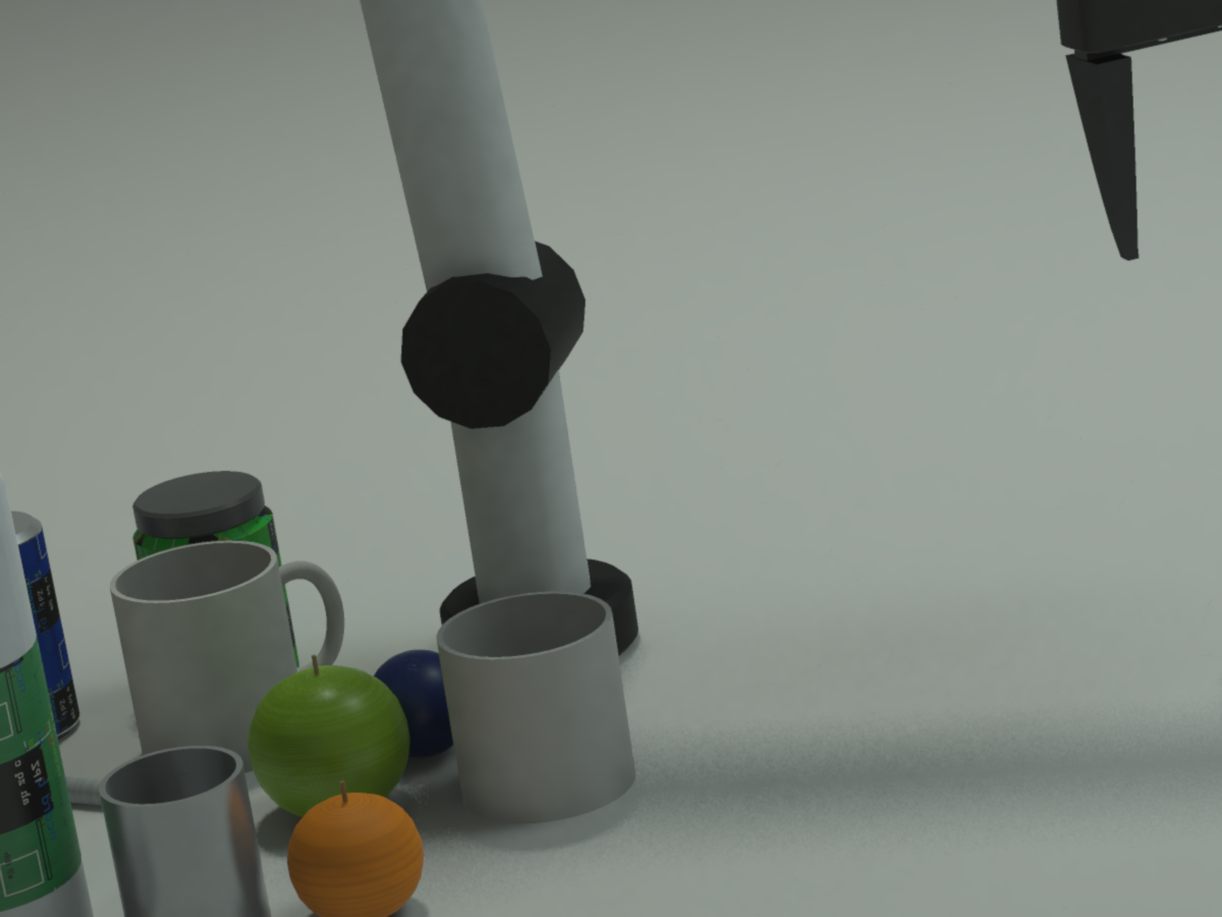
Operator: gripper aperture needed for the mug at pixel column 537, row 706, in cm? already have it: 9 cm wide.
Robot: 9
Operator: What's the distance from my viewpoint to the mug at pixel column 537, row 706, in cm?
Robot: 170
